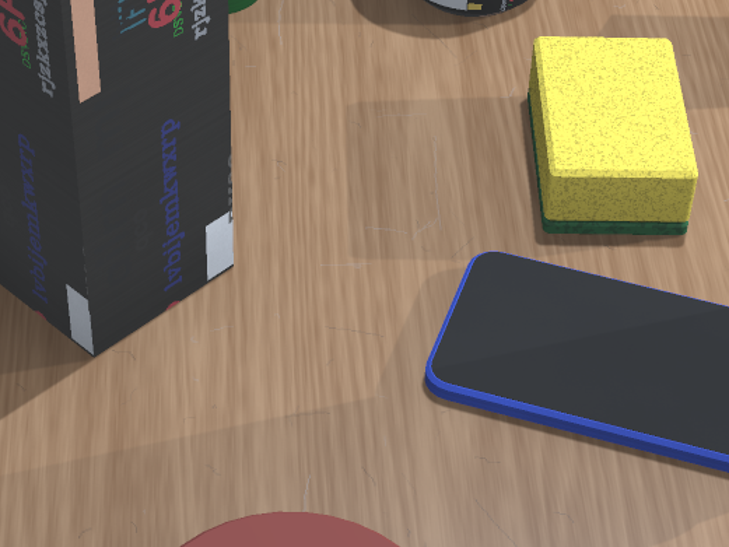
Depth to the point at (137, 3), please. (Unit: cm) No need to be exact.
64
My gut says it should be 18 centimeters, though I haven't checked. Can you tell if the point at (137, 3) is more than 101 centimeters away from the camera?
No.
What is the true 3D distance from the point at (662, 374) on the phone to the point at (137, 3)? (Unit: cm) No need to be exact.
23
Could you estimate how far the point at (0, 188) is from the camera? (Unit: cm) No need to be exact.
70
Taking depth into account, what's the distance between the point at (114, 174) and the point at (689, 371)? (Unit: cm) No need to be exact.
22
